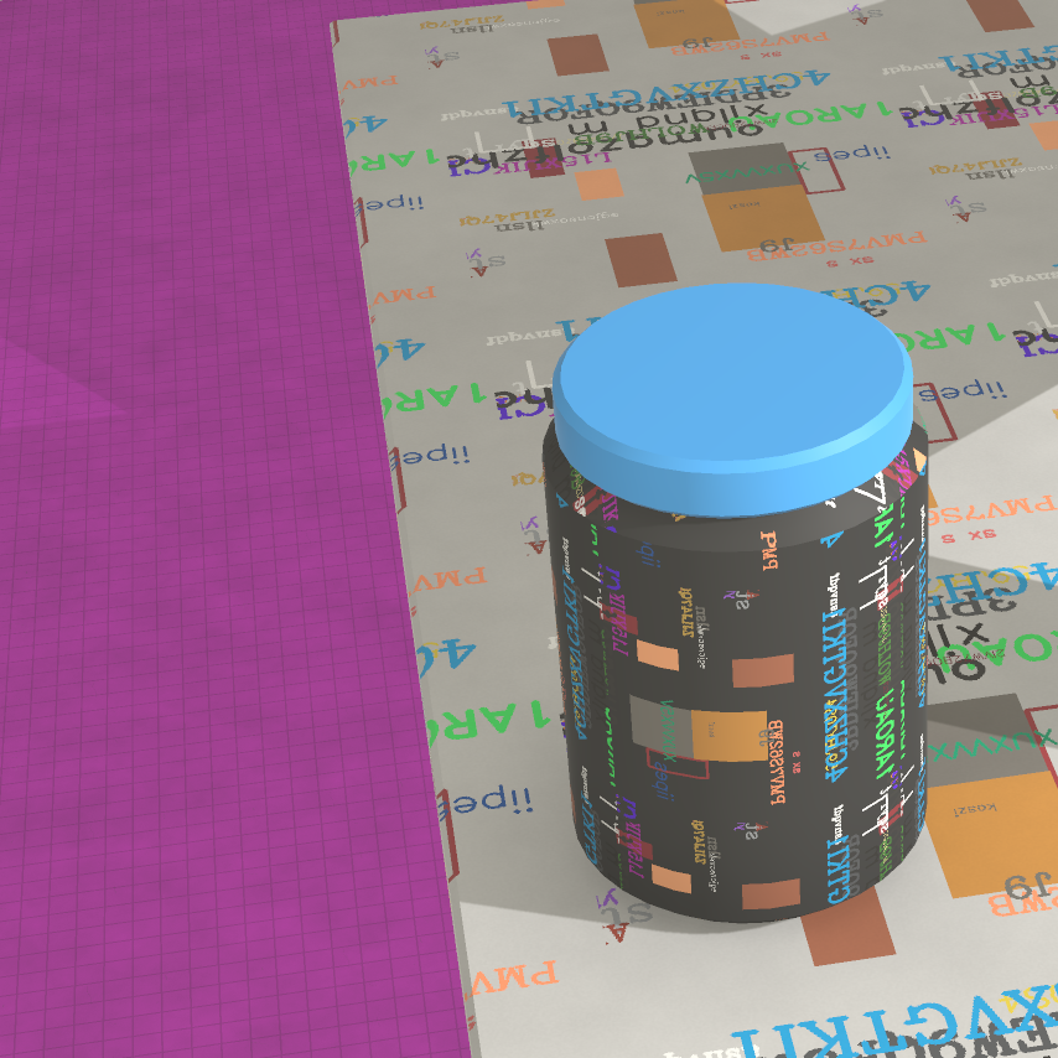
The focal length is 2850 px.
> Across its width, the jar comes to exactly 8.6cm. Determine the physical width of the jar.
8.6cm
